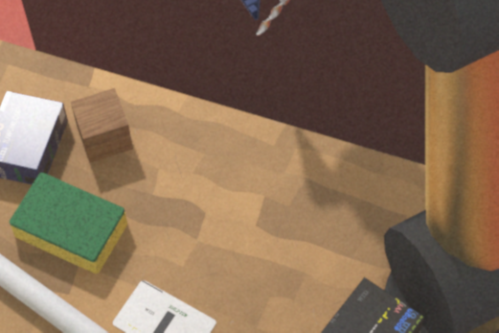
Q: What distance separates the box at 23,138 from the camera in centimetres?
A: 124.4 cm
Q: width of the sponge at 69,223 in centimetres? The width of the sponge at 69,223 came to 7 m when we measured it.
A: I think there's been a mix-up: it looks like 7 cm, not 7 m.
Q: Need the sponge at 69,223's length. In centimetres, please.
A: 10.2 cm
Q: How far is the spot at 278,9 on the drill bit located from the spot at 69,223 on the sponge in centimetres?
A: 30.2 cm
